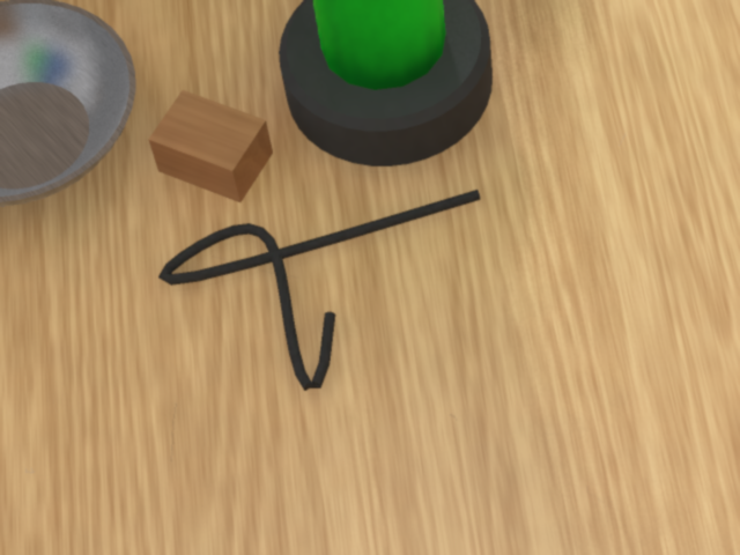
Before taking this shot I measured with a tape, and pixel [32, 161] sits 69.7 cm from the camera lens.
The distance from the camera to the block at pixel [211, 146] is 67.3 cm.
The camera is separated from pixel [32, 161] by 69.7 cm.
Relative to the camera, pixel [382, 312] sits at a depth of 65.3 cm.
